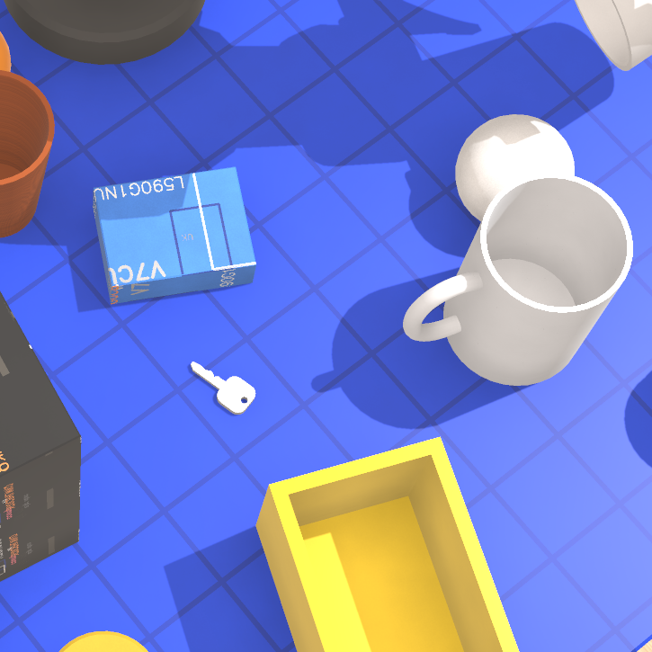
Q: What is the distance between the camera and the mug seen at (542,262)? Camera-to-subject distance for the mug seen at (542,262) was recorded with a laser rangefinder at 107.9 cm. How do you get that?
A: Depth = 107.9 cm, as given
So the depth is 107.9 cm.
